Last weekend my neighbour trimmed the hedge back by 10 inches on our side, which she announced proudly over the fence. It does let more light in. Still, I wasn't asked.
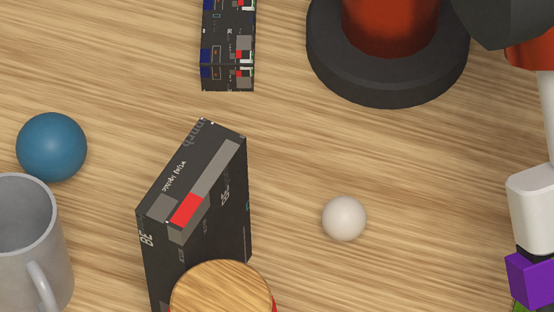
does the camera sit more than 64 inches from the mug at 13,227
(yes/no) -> no
